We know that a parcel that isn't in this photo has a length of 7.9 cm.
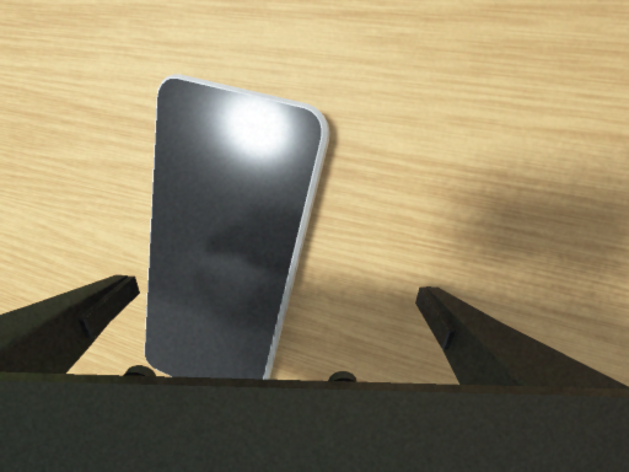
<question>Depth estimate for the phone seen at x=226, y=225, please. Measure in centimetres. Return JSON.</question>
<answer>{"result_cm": 10.7}</answer>
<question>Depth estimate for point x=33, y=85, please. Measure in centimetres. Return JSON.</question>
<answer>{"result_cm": 12.1}</answer>
